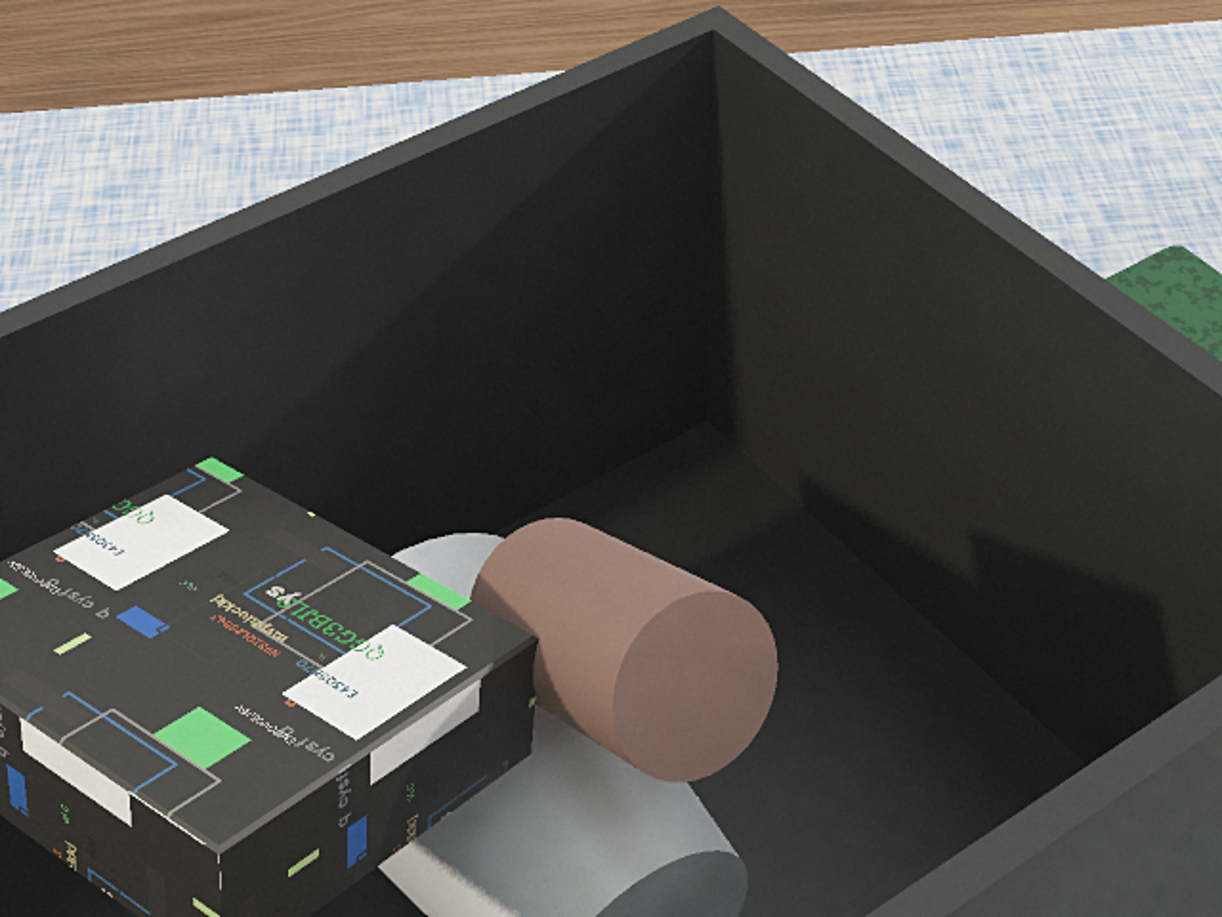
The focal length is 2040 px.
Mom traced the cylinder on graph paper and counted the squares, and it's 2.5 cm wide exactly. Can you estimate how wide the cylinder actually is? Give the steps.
Physical span = 2.5 cm (given)
No estimate is needed, so the answer is 2.5 cm.
